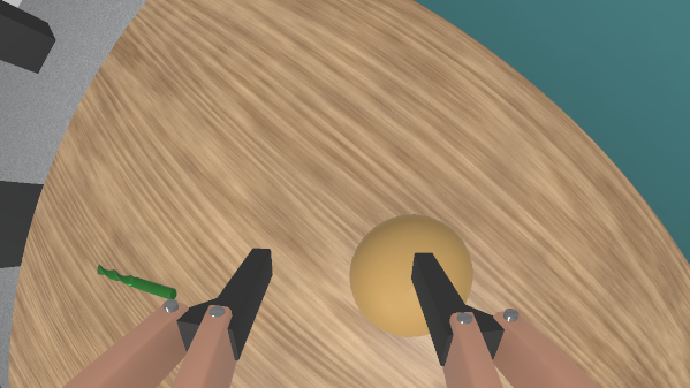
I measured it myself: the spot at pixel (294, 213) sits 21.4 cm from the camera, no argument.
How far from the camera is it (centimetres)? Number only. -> 21.4
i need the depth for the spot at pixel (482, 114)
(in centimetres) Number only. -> 19.4
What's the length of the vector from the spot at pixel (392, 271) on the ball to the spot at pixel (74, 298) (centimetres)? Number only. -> 36.3
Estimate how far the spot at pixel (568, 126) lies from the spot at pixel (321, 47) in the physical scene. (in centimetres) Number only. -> 18.7
